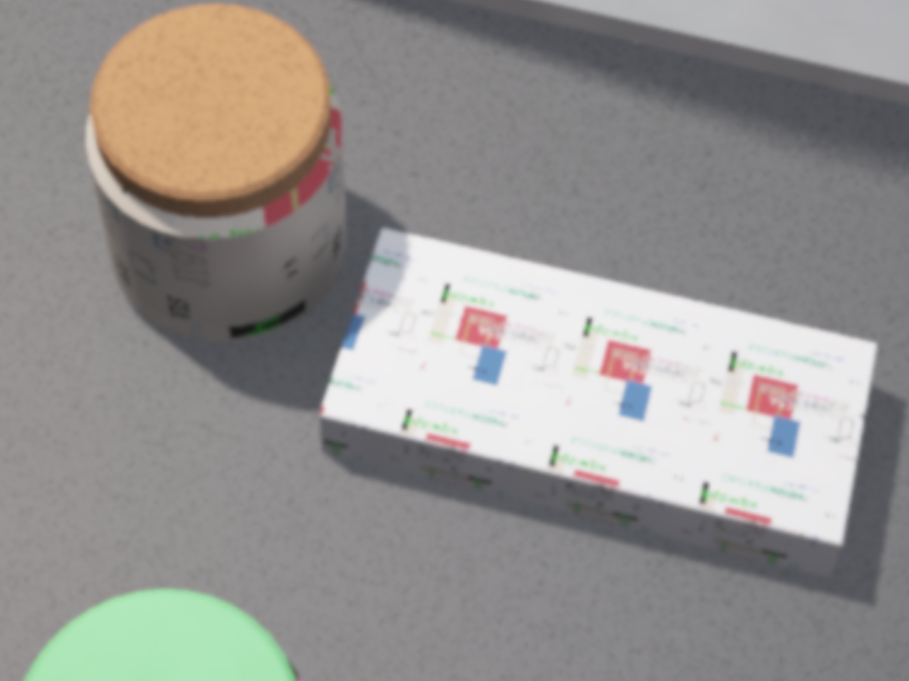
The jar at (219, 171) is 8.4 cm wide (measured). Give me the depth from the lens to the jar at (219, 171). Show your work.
Actual size = 8.4 cm, as given
Edge pixels: (93, 178), (342, 168)
Size in the image = √((342 − 93)² + (178 − 168)²) = 249 px
Focal length ≈ 2200 px
Depth = focal length × actual size / size in the image = 2200 × 8.4 / 249 = 74.2 cm
